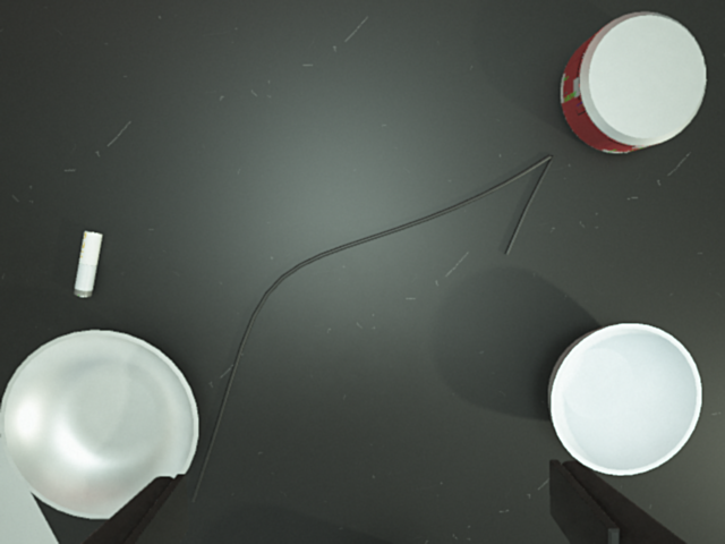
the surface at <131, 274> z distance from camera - 32.8 centimeters
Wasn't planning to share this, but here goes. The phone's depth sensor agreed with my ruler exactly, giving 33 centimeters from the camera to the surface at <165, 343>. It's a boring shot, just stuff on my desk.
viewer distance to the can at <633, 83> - 29.8 centimeters
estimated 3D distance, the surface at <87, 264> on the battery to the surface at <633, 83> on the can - 37.6 centimeters
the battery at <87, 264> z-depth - 31.4 centimeters
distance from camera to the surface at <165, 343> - 33 centimeters
